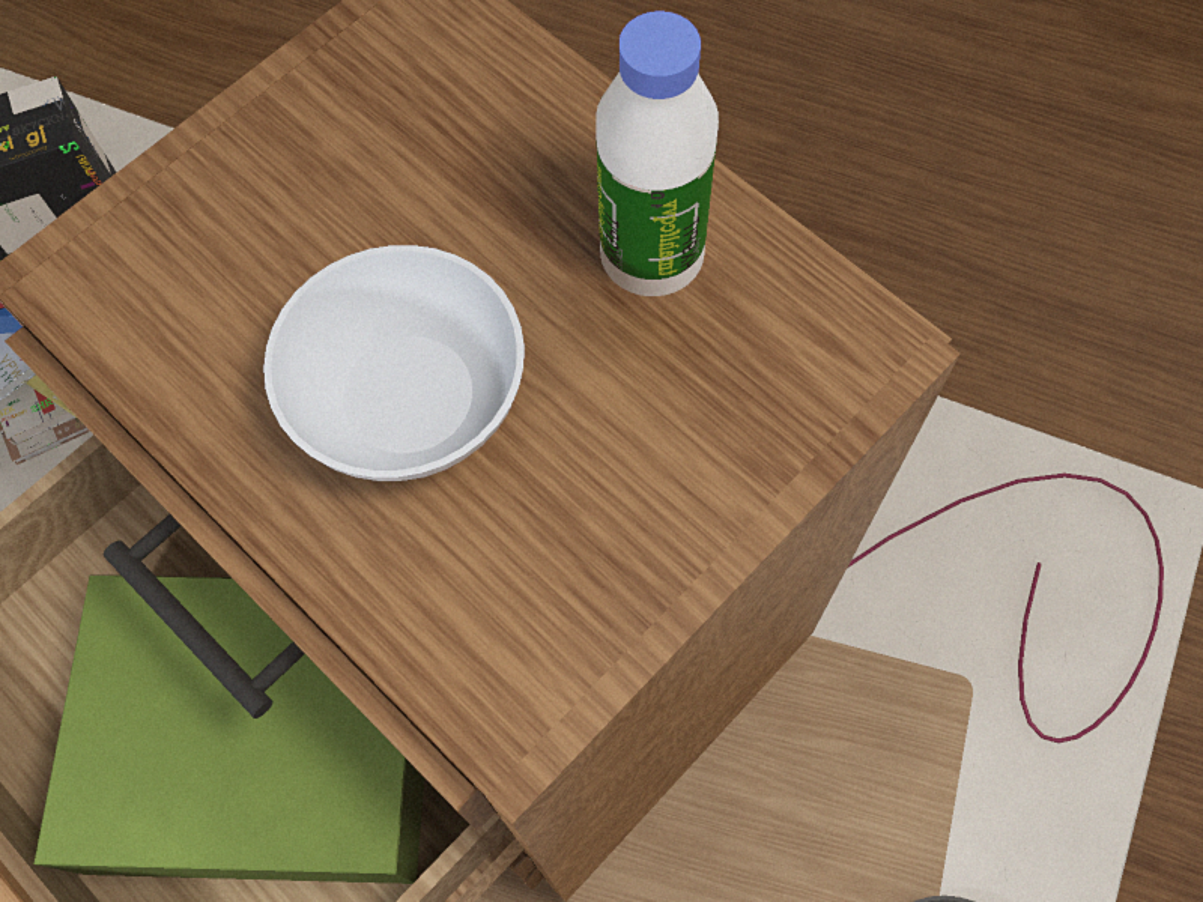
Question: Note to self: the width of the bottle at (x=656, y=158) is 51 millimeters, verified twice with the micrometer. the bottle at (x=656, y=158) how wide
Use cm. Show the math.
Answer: Actual size = 5.1 cm (given)
Answer: 5.1 cm
